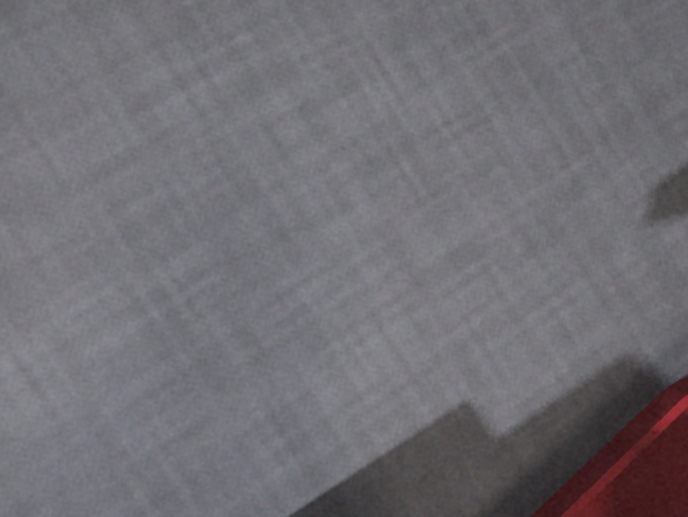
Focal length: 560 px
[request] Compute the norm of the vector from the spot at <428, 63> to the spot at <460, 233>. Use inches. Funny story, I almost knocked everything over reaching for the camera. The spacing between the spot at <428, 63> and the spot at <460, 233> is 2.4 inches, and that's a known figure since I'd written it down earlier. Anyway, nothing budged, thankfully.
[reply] 2.4 inches
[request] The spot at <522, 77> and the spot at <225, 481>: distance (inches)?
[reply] 6.7 inches
